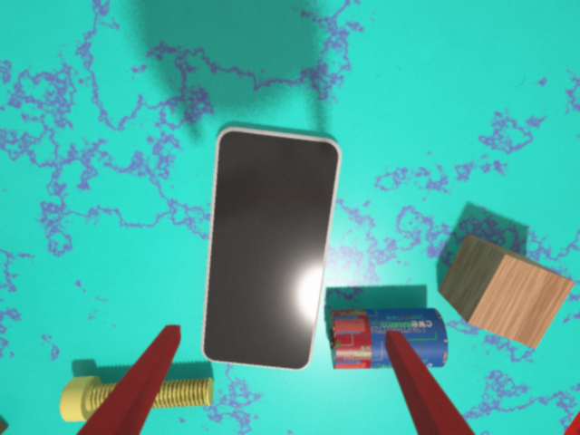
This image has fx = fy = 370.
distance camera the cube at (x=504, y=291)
Around 18.6 centimeters.
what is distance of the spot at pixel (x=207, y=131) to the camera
Around 20.7 centimeters.
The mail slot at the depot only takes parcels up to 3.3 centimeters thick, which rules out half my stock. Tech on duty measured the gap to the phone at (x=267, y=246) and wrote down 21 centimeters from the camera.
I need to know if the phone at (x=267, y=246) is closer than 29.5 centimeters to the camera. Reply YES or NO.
YES.
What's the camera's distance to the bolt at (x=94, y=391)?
Around 22.2 centimeters.
